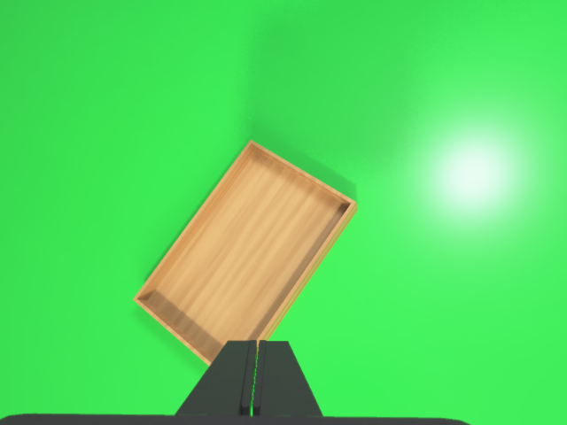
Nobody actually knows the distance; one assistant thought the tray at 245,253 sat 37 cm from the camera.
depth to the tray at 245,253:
28.1 cm
